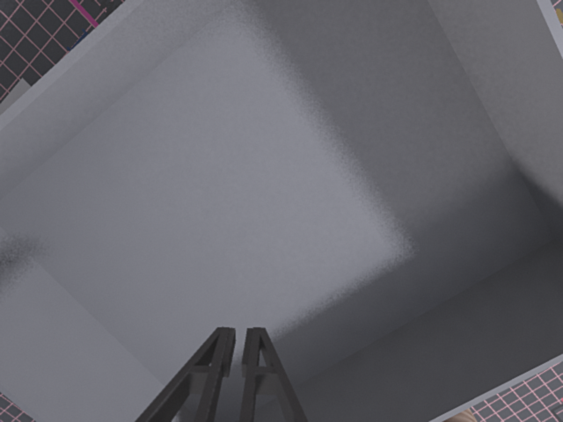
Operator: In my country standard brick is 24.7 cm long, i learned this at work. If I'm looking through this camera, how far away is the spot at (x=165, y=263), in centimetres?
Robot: ~24.2 cm
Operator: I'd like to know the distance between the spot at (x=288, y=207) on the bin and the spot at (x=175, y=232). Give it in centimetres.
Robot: ~7.7 cm
